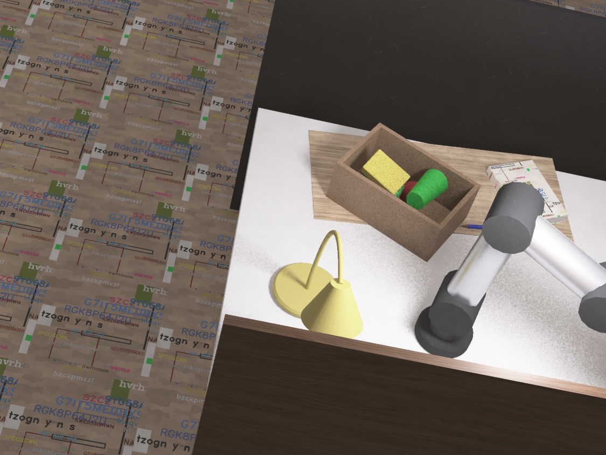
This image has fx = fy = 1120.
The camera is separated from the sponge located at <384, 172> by 8.8 feet.
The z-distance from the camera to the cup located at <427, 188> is 8.8 feet.
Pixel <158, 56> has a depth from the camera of 13.6 feet.
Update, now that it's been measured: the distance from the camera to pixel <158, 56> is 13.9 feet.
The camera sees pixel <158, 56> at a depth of 13.9 feet.
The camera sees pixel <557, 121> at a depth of 11.1 feet.
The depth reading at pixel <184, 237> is 12.1 feet.
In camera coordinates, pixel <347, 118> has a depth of 11.3 feet.
